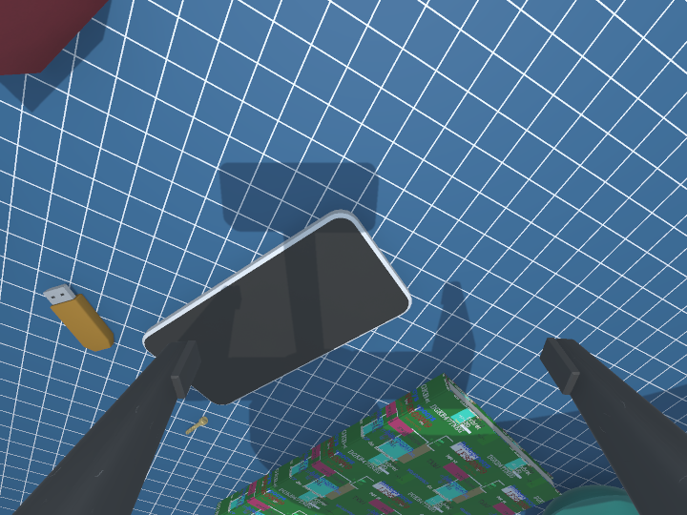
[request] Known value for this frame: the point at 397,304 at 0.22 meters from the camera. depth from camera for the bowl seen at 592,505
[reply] 0.336 meters
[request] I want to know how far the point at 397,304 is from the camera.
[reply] 0.22 meters
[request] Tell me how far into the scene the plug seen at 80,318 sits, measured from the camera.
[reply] 0.225 meters
